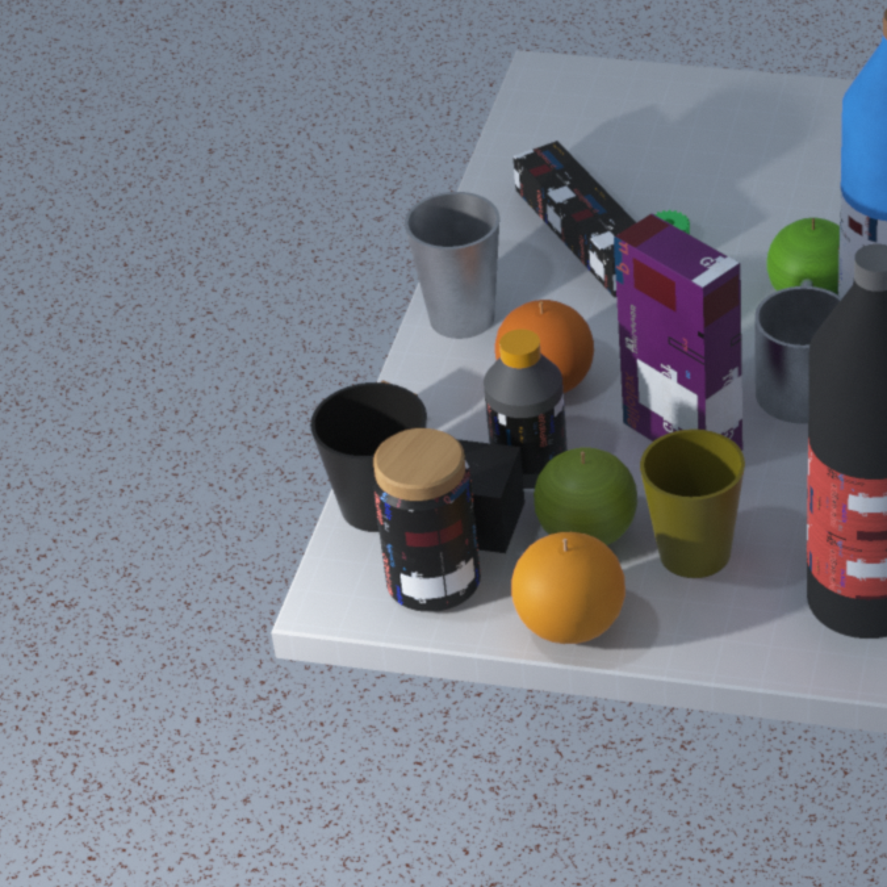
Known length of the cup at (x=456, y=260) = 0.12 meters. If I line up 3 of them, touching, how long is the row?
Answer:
0.36 meters
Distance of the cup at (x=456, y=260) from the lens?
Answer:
2.18 meters
